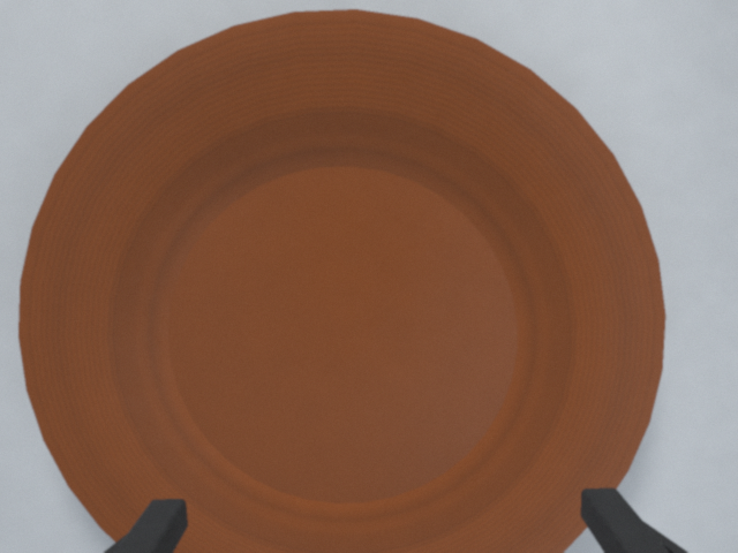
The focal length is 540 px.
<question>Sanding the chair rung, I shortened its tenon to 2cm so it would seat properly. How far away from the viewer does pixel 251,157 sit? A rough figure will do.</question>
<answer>18cm, roughly.</answer>
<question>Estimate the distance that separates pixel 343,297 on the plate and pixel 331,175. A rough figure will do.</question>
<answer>That's roughly 4cm.</answer>
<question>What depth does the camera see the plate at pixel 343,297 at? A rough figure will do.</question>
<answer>The depth is 20cm.</answer>
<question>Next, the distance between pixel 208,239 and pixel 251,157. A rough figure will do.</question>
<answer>3cm or so.</answer>
